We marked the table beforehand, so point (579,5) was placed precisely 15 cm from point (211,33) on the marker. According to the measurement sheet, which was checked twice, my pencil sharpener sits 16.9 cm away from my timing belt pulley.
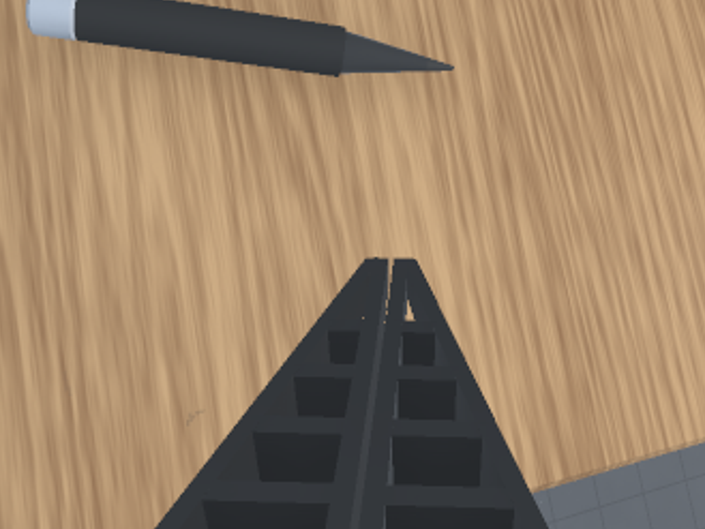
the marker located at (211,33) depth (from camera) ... 24.5 cm
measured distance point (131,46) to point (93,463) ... 13.4 cm
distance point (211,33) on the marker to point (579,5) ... 15 cm
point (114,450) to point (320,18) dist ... 16.2 cm
